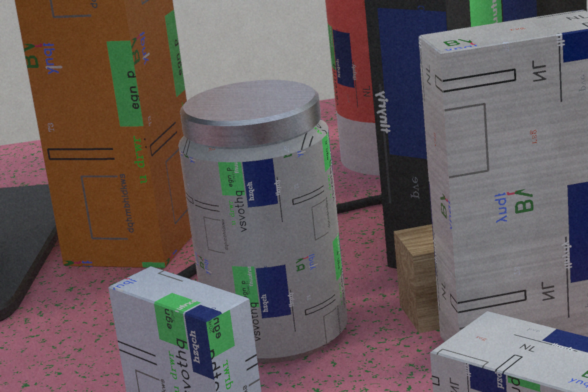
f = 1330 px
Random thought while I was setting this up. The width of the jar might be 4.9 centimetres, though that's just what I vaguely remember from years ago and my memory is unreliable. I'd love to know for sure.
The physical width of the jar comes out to 7.7 centimetres.
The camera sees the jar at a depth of 67.3 centimetres.
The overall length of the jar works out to 15.2 centimetres.
